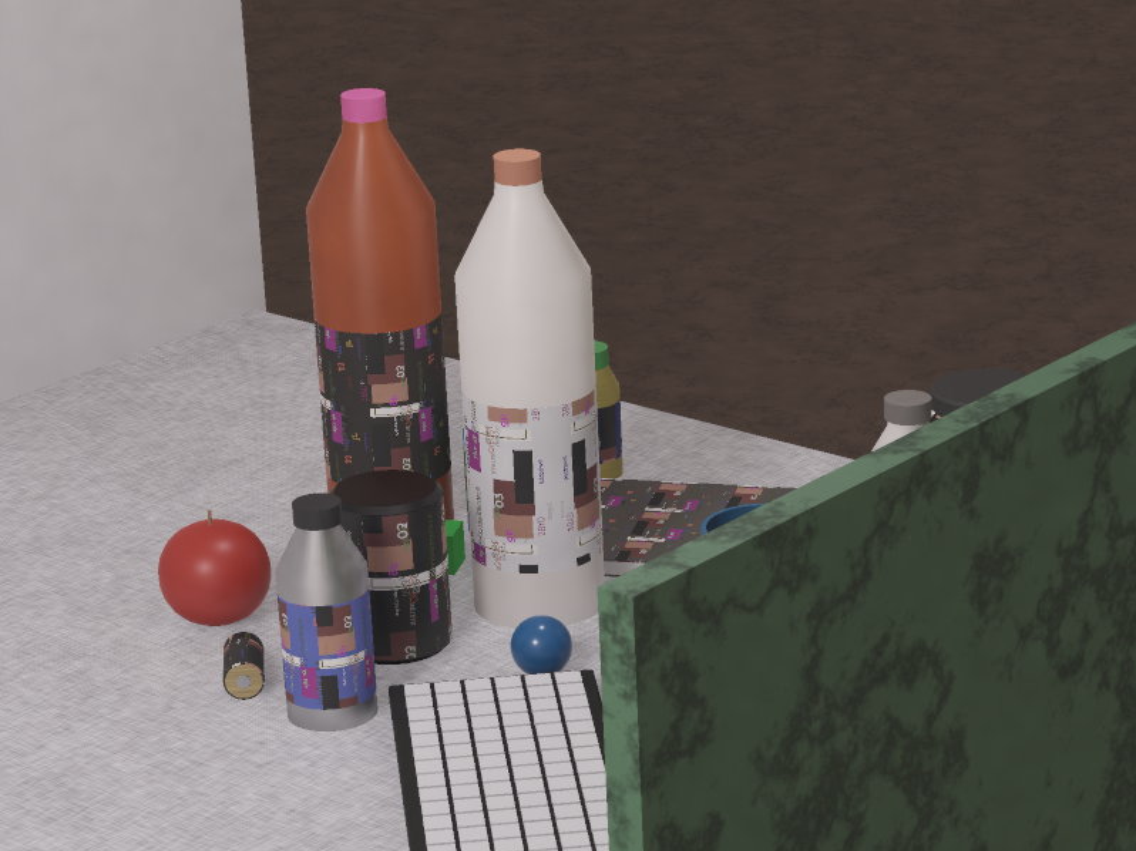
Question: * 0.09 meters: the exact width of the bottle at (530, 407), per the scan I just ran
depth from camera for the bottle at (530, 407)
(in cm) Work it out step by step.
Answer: True size ≈ 9.0 cm (as stated)
Edge pixels: (461, 391), (595, 385)
Size in the image = √((595 - 461)² + (391 - 385)²) = 134 px
Focal length ≈ 3610 px
Depth = focal length · true size / size in the image = 3610 · 9.0 / 134 = 242.5 cm
